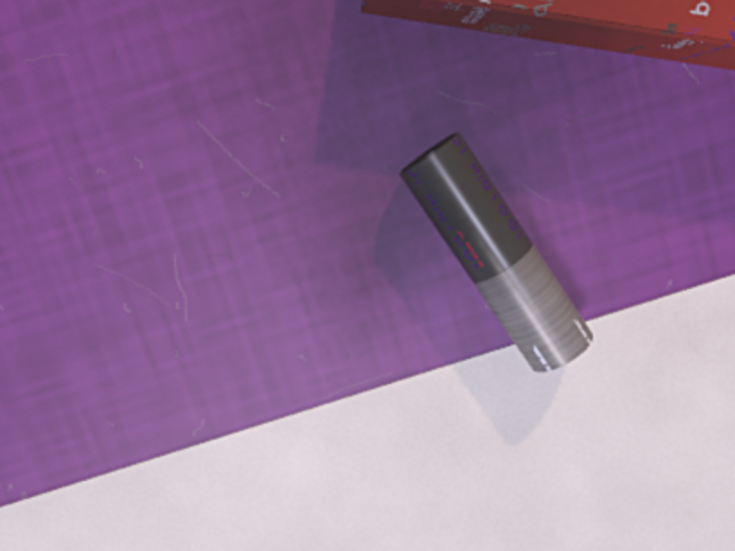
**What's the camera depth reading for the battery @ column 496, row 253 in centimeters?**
19.4 centimeters

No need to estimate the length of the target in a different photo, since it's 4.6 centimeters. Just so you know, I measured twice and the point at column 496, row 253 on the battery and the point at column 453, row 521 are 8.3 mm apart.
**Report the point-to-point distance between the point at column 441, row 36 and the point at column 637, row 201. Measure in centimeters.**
6.9 centimeters

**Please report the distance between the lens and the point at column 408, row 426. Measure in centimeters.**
21.7 centimeters

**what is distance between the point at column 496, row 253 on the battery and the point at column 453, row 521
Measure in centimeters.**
8.3 mm can't be right. It looks like about 8.3 centimeters.

